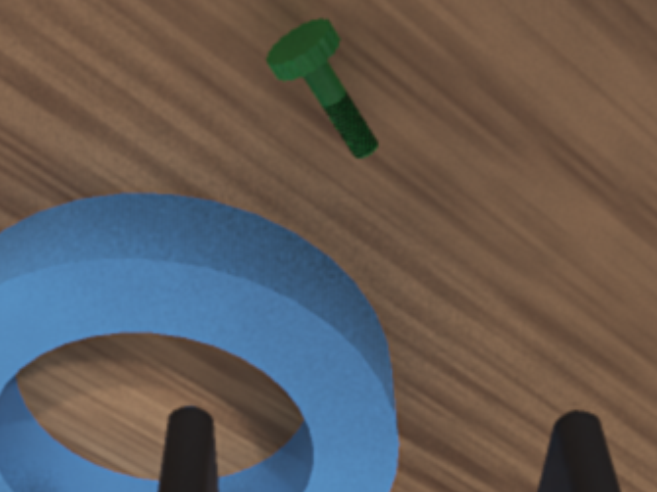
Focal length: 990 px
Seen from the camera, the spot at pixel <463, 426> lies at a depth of 262mm.
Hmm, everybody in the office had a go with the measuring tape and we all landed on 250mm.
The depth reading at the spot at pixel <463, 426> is 250mm.
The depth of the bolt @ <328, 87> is 183mm.
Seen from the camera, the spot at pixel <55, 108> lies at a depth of 195mm.
